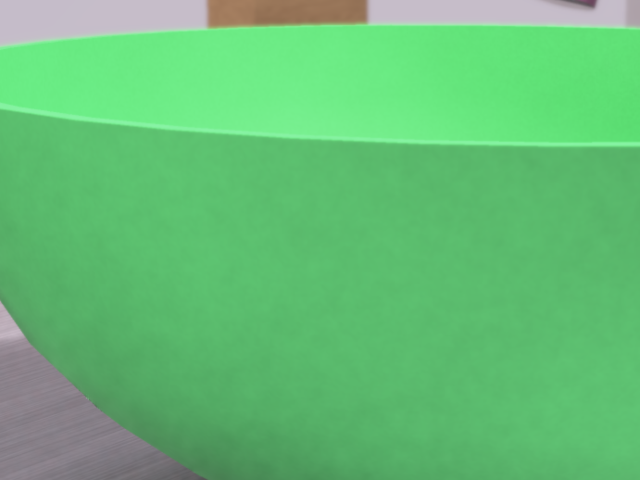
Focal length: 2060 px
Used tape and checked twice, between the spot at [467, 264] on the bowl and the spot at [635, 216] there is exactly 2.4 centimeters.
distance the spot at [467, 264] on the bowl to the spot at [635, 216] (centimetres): 2.4
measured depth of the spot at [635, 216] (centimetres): 28.2
